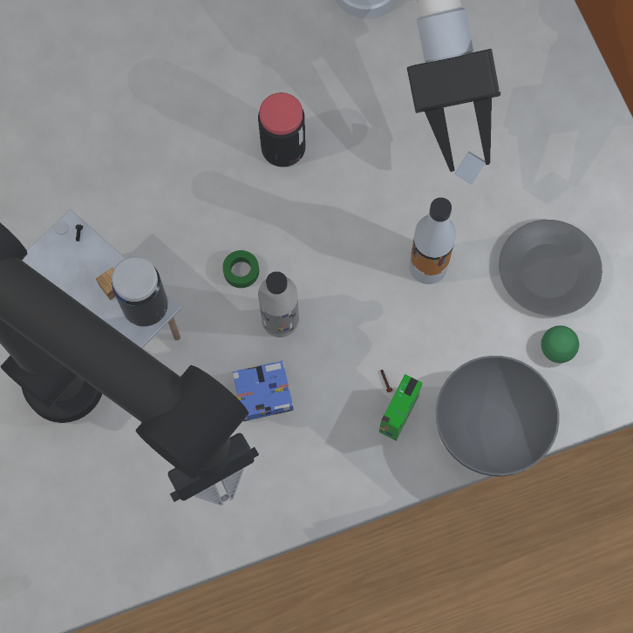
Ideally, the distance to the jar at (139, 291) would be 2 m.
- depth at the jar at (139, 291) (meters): 1.7
